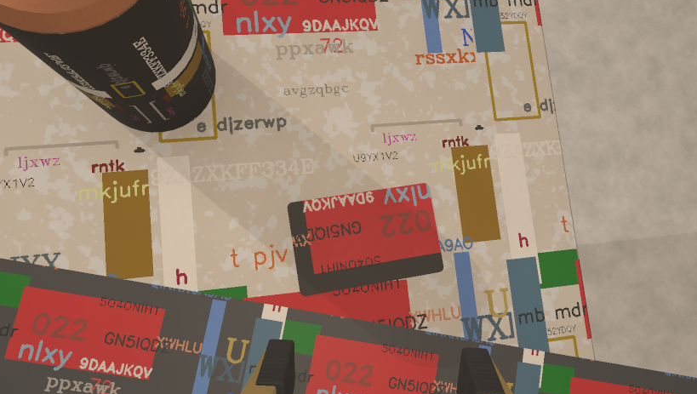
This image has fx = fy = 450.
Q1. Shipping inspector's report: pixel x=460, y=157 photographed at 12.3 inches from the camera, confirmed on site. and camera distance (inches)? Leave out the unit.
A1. 12.3

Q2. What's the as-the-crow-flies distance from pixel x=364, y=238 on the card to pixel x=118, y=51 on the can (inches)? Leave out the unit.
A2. 7

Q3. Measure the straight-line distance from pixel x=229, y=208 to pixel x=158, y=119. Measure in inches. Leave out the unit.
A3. 2.7

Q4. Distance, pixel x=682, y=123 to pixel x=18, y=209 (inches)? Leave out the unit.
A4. 61.1

